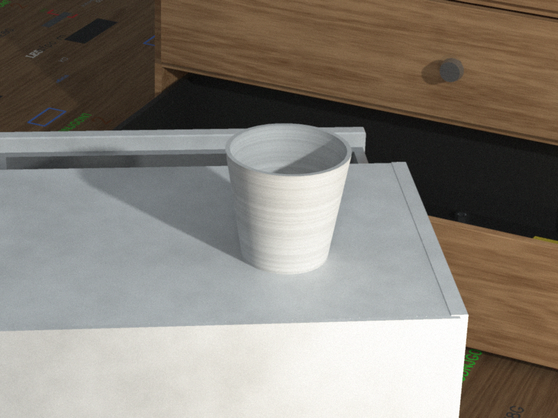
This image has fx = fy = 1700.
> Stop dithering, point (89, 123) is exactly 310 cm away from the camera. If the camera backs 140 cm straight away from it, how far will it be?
That comes to 450 cm.
